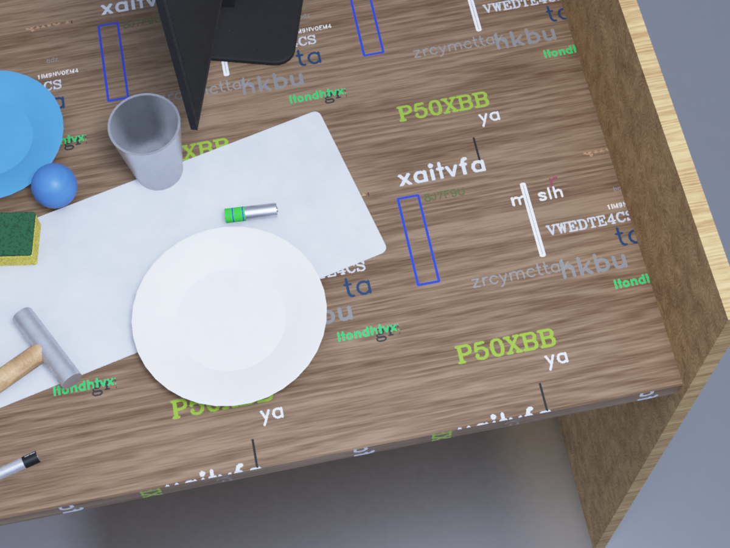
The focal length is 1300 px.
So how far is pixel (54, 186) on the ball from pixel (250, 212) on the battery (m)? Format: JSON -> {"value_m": 0.24}
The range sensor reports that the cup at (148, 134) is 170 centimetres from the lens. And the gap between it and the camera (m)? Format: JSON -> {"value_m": 1.7}
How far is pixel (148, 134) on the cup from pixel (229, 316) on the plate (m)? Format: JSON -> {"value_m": 0.27}
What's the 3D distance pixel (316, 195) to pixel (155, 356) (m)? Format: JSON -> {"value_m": 0.3}
